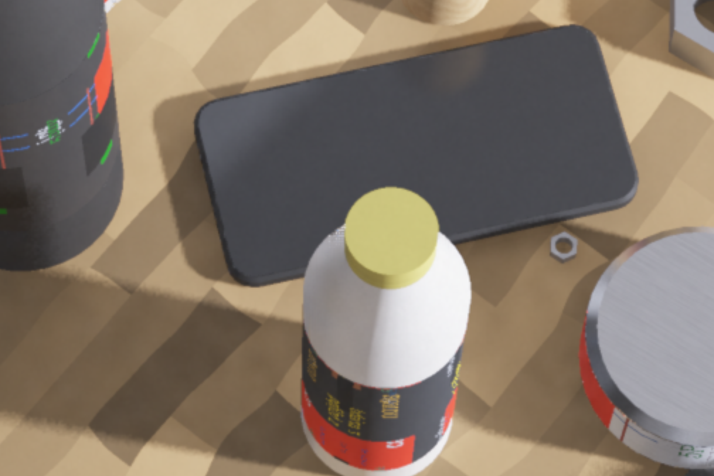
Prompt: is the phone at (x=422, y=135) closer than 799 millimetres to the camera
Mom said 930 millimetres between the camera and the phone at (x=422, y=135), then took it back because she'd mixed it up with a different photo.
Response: No

